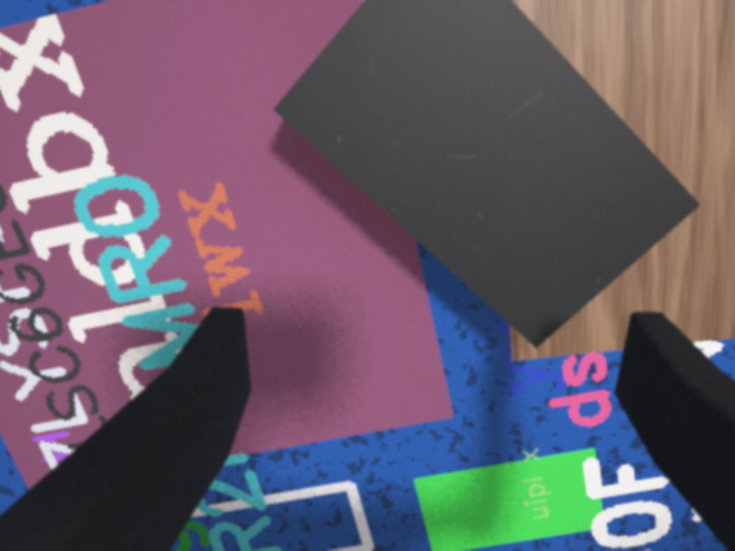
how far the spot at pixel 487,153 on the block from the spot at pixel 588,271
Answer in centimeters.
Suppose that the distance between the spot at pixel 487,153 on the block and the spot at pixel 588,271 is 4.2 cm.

4.2 cm.

